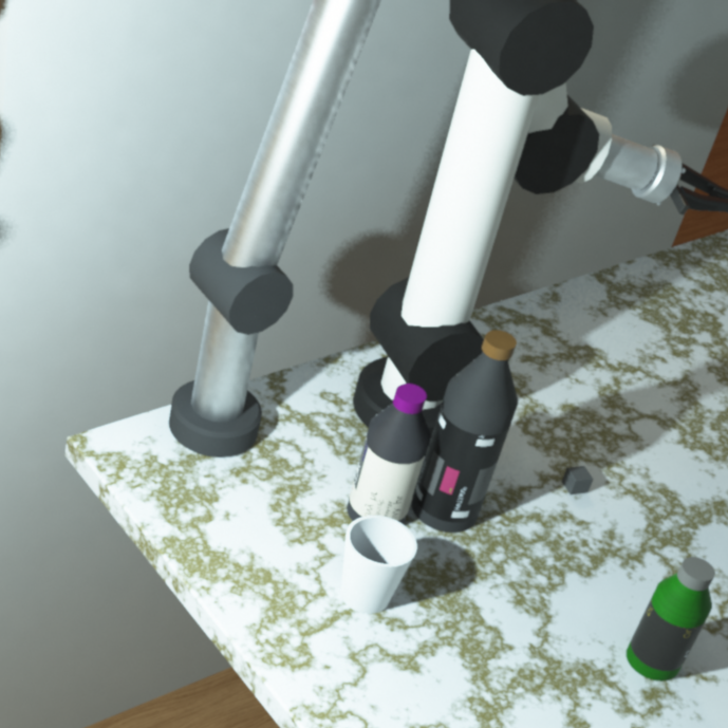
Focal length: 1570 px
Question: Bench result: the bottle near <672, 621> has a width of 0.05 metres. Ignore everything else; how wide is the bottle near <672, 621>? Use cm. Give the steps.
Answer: Actual size ~ 5.0 cm (from the question)
Answer: 5.0 cm
